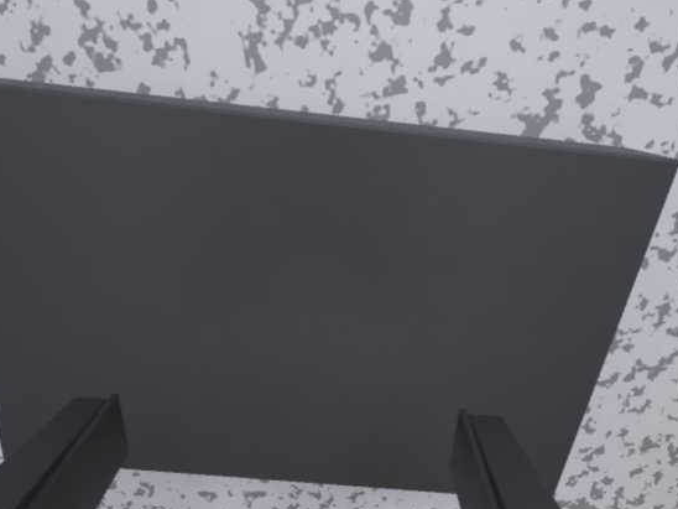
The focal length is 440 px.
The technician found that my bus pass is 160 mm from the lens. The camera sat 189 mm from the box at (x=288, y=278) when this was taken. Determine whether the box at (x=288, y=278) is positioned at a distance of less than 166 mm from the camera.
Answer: no
